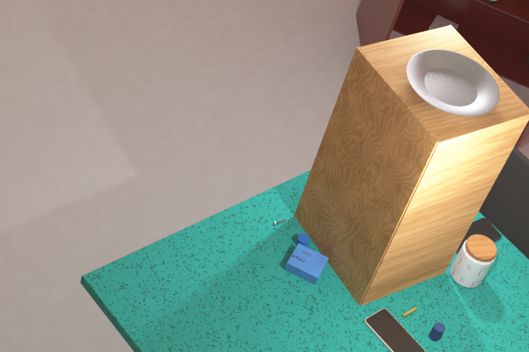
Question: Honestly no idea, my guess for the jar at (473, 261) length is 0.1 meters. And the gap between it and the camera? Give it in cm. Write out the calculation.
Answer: Actual size ≈ 13.9 cm
Edge pixels: (459, 283), (487, 237)
Apparent size = √((487 − 459)² + (283 − 237)²) = 54 px
Focal length ≈ 1090 px
Depth = focal length × actual size ÷ apparent size = 1090 × 13.9 ÷ 54 = 280.6 cm
